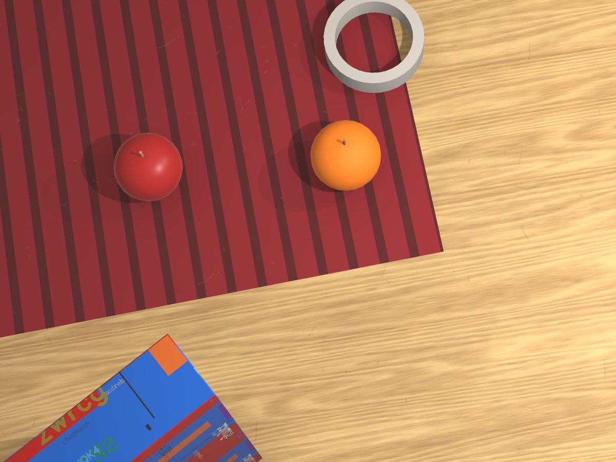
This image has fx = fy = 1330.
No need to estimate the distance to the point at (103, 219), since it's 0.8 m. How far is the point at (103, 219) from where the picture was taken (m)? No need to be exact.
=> 0.8 m.
